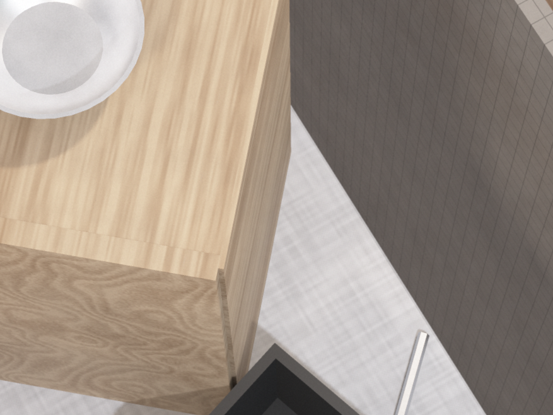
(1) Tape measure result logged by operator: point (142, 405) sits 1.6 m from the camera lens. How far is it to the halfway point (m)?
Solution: 0.8
